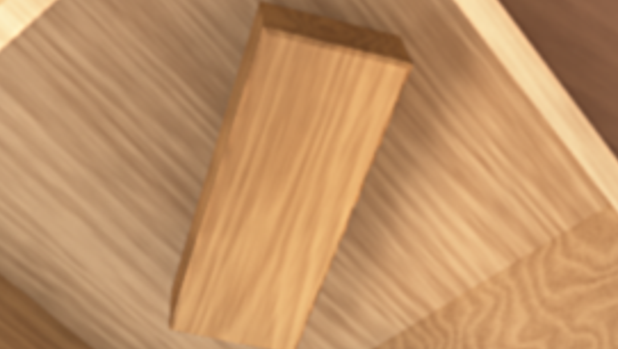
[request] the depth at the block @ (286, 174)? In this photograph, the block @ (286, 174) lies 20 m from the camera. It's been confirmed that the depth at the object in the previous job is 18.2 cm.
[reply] It looks closer to 19.7 cm, so I'd double-check that 20 m.
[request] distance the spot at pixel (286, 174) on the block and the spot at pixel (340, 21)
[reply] 3.6 cm
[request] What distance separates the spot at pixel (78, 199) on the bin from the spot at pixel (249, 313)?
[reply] 5.1 cm
